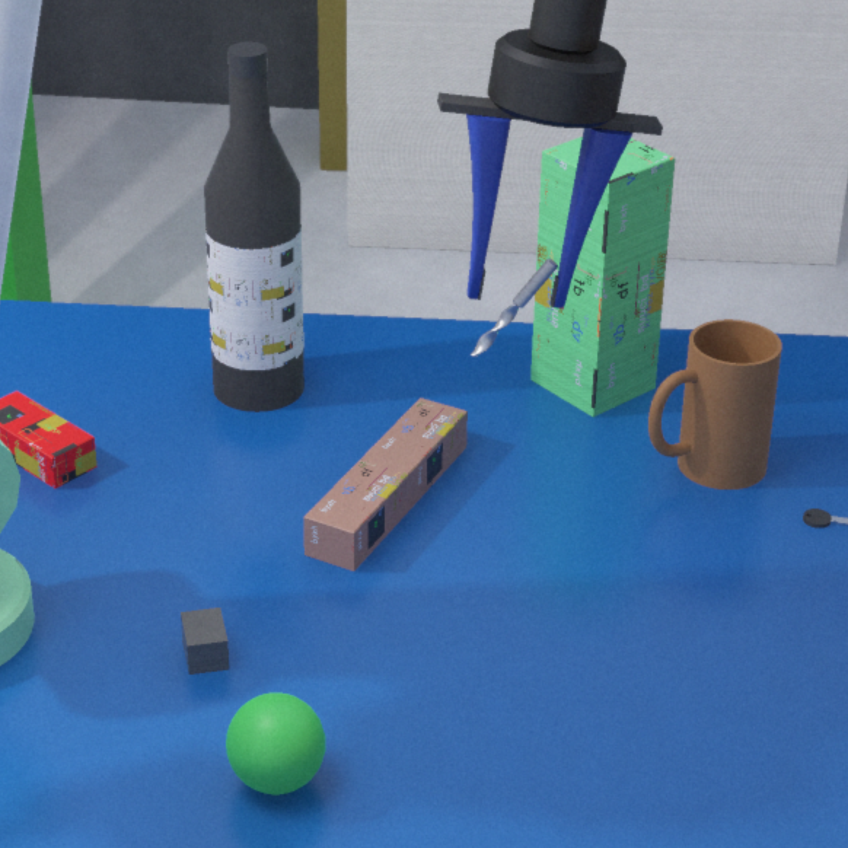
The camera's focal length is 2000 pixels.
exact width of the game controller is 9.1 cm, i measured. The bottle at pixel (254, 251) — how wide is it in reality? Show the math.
Distance: about 156.4 cm
Endpoints: (205, 229), (300, 225)
Apparent span = sqrt((300 - 205)^2 + (229 - 225)^2) = 95 px
Real span = distance * apparent span / focal length = 156.4 * 95 / 2000 = 7.4 cm
